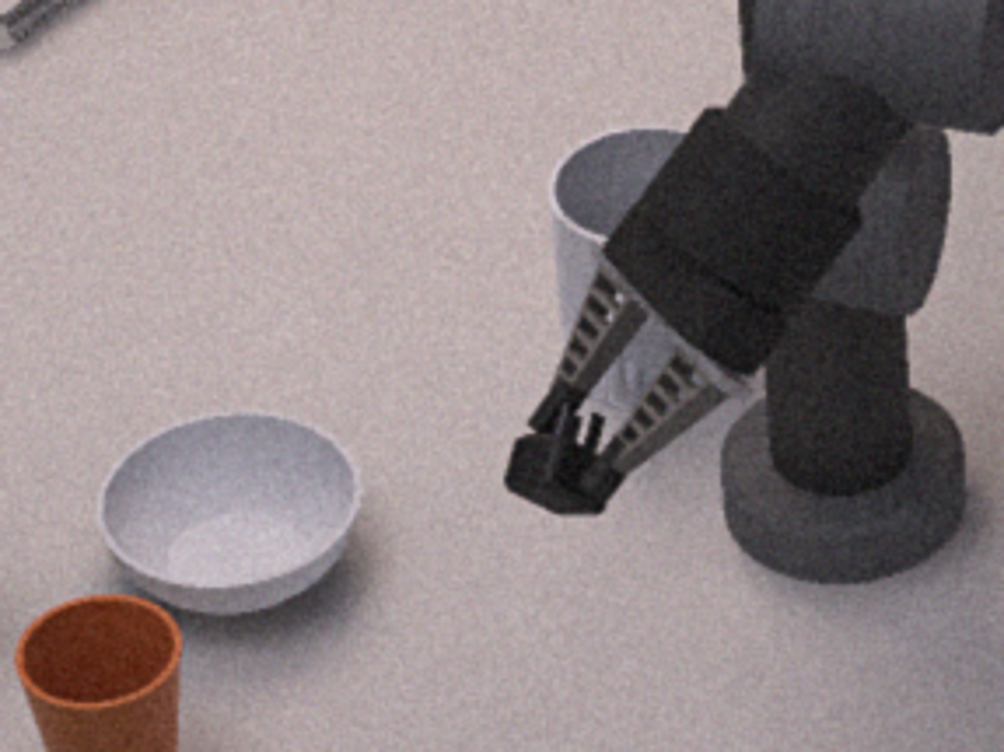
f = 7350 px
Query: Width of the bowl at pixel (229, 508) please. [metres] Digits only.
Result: 0.11
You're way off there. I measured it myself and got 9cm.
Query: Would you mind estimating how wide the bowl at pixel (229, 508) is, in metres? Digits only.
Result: 0.09
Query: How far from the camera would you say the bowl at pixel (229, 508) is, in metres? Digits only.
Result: 2.63
